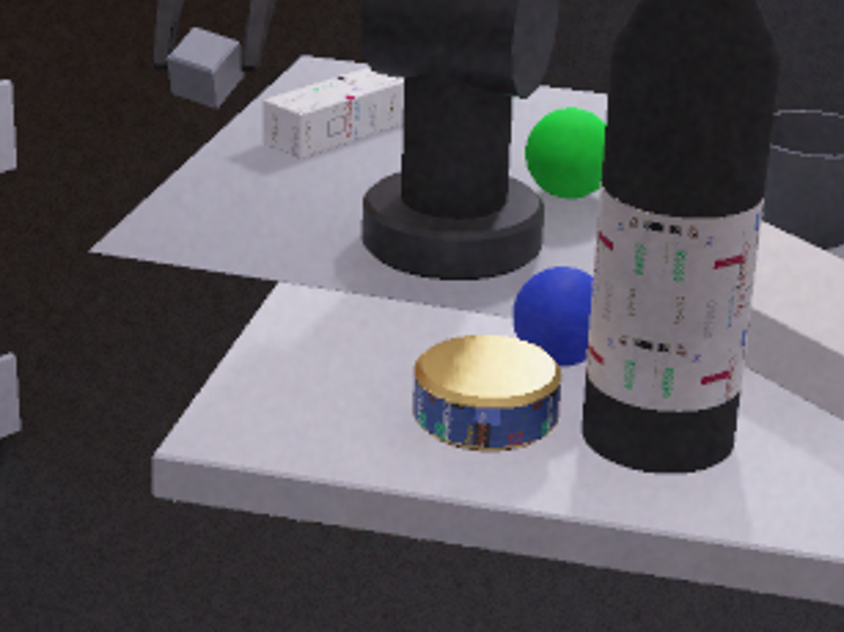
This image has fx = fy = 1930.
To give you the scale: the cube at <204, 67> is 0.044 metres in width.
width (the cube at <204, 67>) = 0.044 metres
